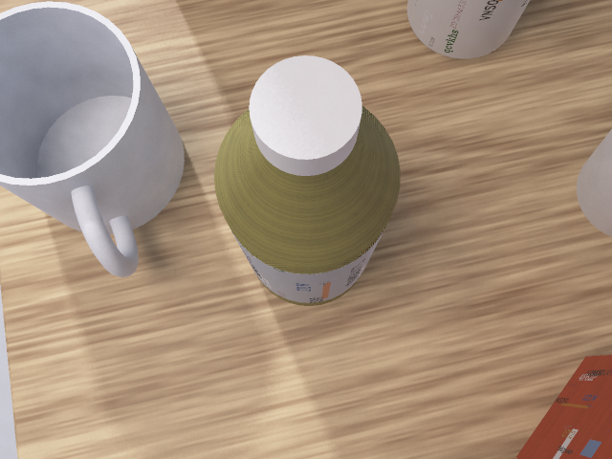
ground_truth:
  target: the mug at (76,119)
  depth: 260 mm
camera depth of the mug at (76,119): 260 mm
